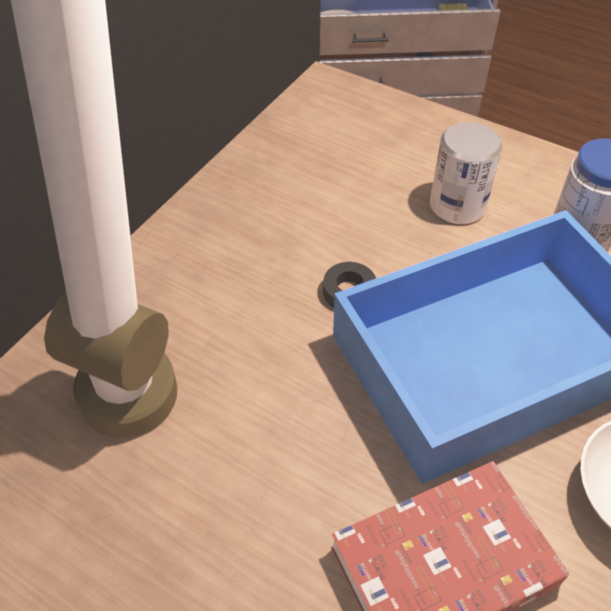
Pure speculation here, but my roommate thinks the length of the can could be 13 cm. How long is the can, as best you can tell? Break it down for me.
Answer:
Depth ≈ 91.5 cm
Opposite edges: (451, 222), (476, 123)
Size in pixels = √((476 - 451)² + (222 - 123)²) = 102 px
Focal length ≈ 730 px
Physical size = depth × size in pixels / focal length = 91.5 × 102 / 730 = 12.8 cm
